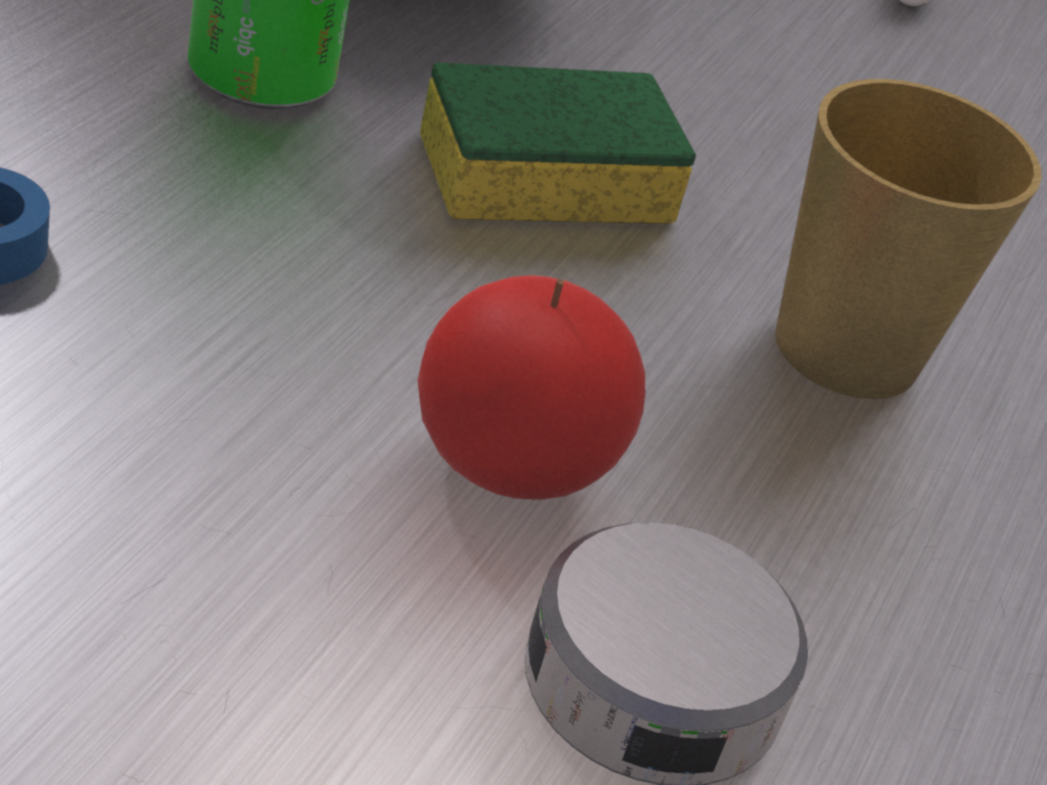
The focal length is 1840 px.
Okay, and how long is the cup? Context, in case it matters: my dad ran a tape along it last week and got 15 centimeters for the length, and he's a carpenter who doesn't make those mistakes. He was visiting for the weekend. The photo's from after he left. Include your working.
Actual size = 15.0 cm (as stated)
So the length is 15.0 cm.
